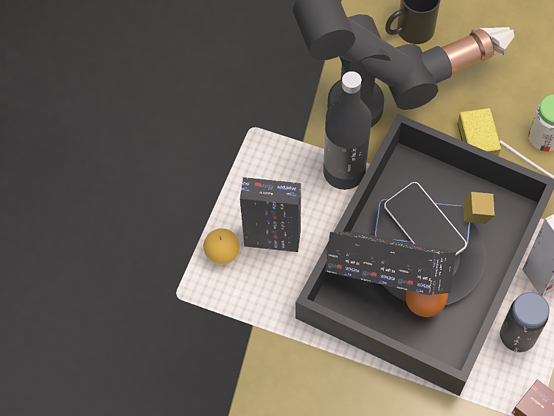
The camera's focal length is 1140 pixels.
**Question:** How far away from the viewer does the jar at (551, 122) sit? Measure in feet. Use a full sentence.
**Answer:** The range from the camera to the jar at (551, 122) is 6.5 feet.

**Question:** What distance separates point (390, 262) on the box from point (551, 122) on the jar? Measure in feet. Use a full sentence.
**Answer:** The distance from point (390, 262) on the box to point (551, 122) on the jar is 1.3 feet.

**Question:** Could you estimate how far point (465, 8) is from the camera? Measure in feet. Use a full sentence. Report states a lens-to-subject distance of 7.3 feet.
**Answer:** Point (465, 8) is at a depth of 7.3 feet.

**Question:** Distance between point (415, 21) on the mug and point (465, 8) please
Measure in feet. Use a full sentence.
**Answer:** The distance from point (415, 21) on the mug to point (465, 8) is 0.5 feet.

